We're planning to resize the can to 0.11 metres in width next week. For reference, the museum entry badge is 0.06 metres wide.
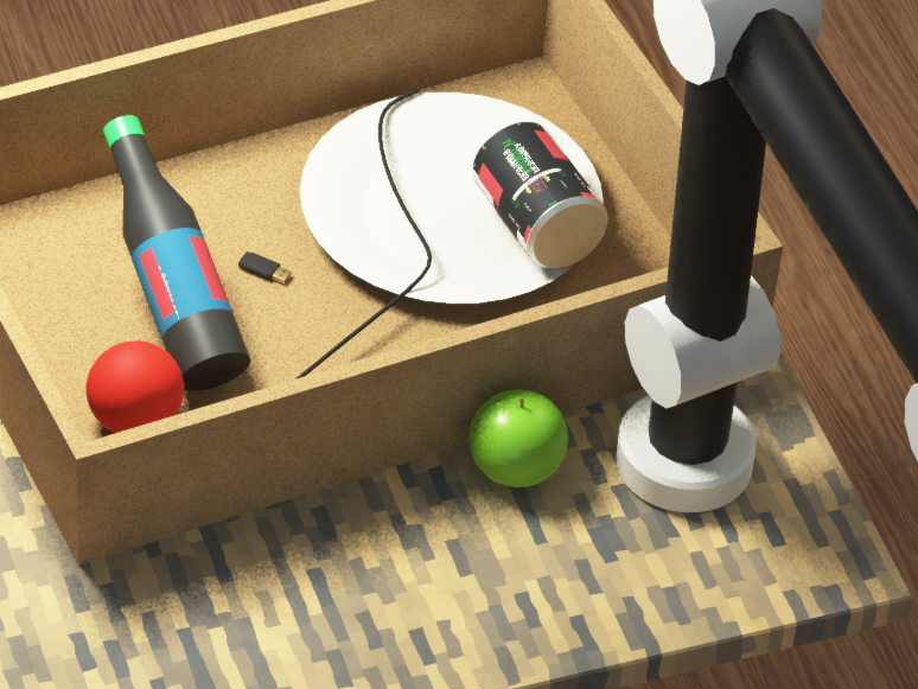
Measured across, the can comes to 0.07 metres.
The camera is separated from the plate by 3.33 metres.
